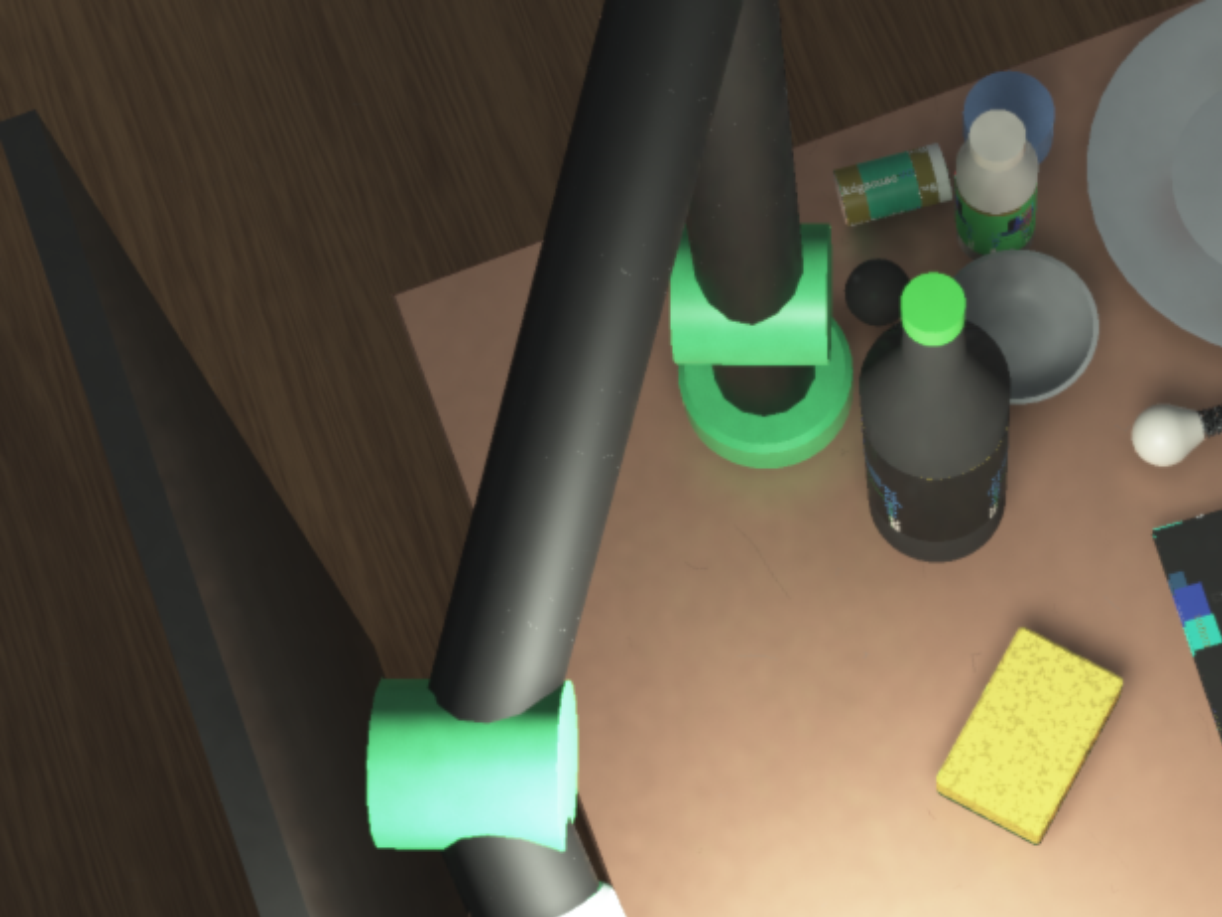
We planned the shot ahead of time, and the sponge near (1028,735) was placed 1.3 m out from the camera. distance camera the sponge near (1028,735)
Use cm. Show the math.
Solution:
Depth = 130.0 cm, as given
There's nothing to calculate: the depth is 130.0 cm.
